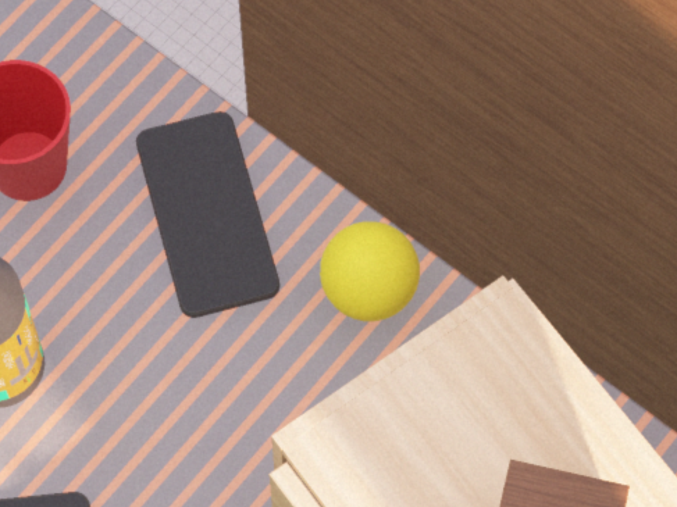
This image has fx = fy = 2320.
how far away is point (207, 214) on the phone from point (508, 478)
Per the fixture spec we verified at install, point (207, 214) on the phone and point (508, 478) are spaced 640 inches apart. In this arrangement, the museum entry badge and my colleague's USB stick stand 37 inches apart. 640 inches can't be right. It looks like about 18 inches.
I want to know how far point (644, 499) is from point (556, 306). 36 inches.
